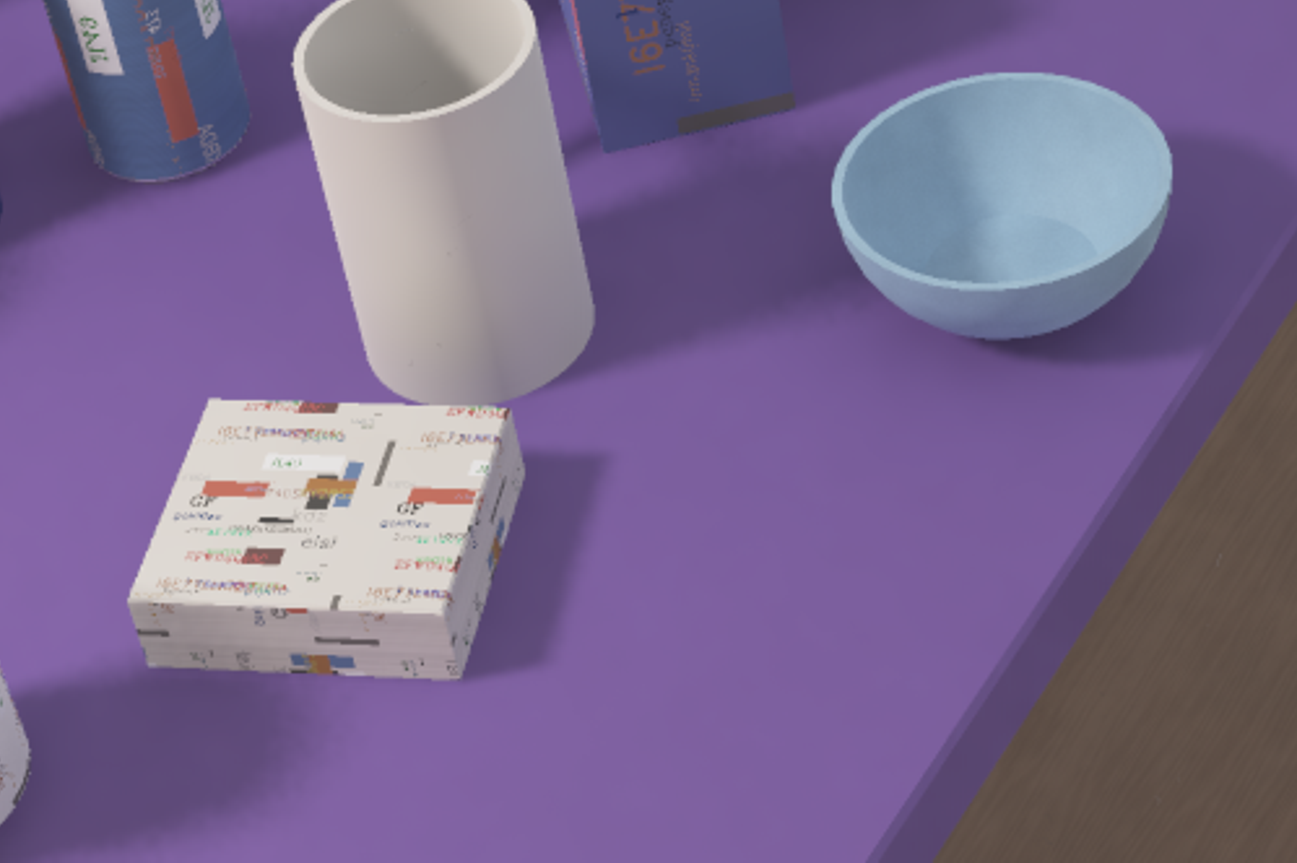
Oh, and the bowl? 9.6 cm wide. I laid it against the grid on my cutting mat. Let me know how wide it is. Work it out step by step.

Actual size = 9.6 cm (your figure)
So the width is 9.6 cm.
